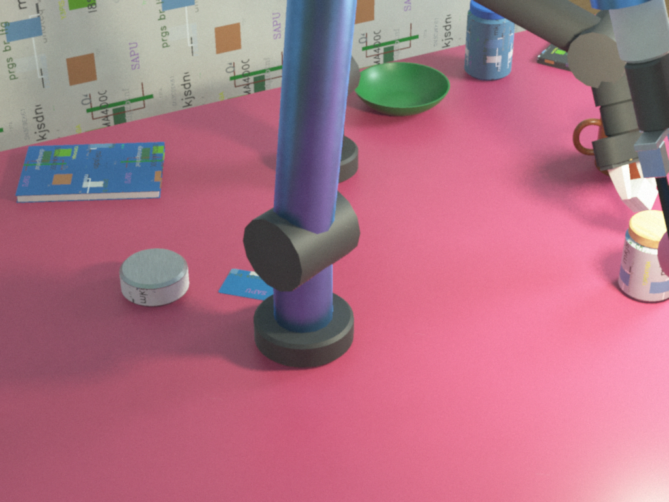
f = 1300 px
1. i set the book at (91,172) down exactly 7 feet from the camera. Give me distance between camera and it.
7 feet
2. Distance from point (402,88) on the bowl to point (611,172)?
2 feet
